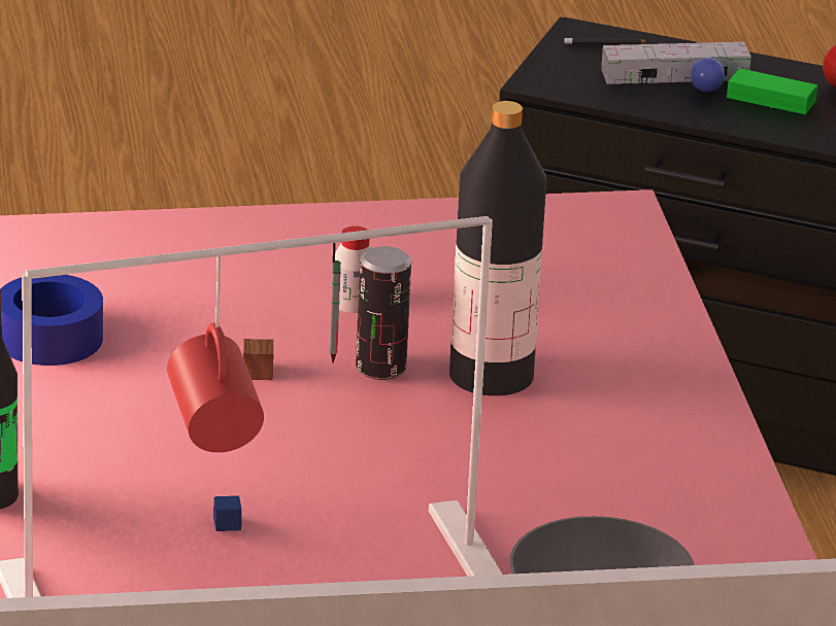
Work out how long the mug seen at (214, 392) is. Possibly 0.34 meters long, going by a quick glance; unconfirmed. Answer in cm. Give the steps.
Depth ≈ 381.5 cm
Edges: (194, 337), (236, 449)
Size in the image = sqrt((236 - 194)^2 + (449 - 337)^2) = 120 px
Focal length ≈ 4110 px
True size = depth * size in the image / focal length = 381.5 * 120 / 4110 = 11.1 cm
